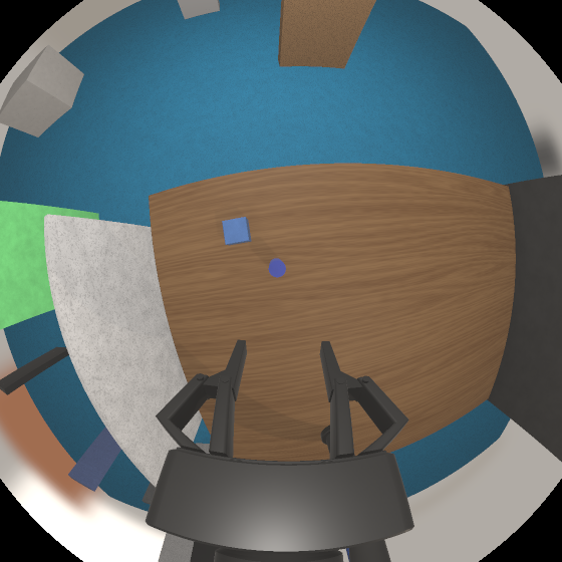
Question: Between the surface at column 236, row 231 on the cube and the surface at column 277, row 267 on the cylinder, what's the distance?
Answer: approximately 105 mm

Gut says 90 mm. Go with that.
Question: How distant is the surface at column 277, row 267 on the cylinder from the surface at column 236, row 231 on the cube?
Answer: approximately 105 mm

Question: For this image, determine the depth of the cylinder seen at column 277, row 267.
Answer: approximately 361 mm

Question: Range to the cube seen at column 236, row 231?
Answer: approximately 381 mm

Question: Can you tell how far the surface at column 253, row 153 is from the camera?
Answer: approximately 1118 mm

